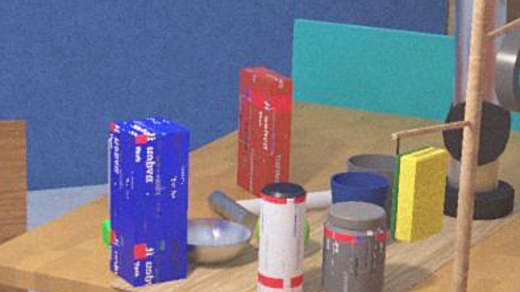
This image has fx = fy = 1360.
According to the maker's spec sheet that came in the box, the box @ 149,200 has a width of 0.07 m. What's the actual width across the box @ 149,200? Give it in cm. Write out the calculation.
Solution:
Physical size ≈ 7.0 cm (your figure)
Answer: 7.0 cm
